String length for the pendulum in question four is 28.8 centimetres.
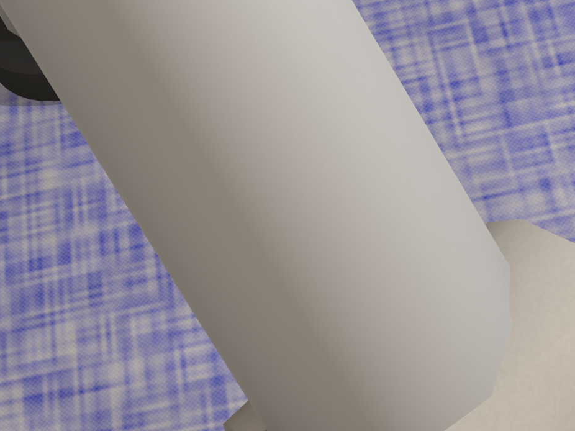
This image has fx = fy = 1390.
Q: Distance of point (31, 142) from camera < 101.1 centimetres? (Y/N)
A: Y.
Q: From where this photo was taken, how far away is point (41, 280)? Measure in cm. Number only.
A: 75.1
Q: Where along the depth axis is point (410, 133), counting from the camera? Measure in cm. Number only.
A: 24.2
